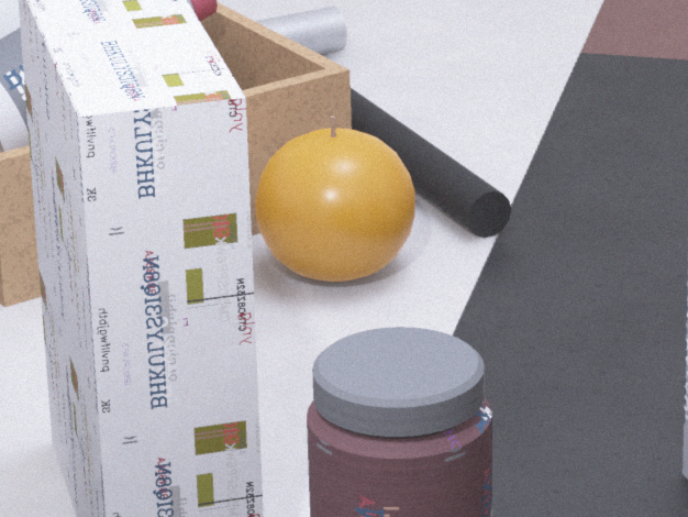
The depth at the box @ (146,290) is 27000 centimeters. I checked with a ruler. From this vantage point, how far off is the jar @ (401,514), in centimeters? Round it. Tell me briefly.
About 94 centimeters from the camera.
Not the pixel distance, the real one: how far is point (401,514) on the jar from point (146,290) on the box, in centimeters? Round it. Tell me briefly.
Looks like 13 centimeters.
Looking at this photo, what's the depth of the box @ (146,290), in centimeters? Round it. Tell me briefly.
27000 centimeters can't be right. It looks like about 100 centimeters.
